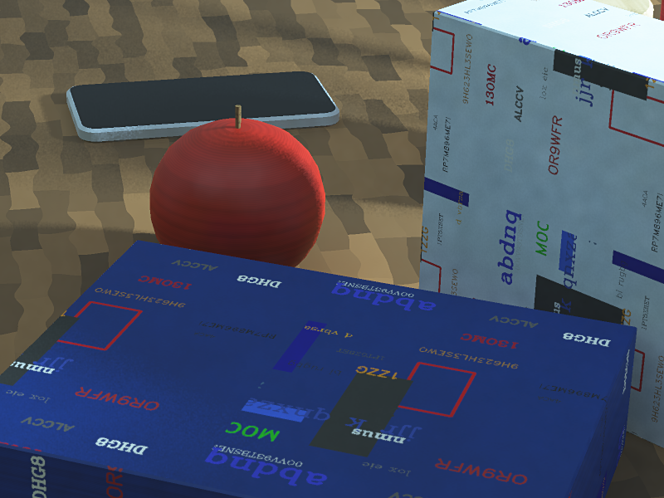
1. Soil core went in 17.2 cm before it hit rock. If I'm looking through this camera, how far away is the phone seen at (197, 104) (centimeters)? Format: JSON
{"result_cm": 103.9}
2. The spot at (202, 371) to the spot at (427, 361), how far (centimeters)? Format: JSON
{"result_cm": 8.2}
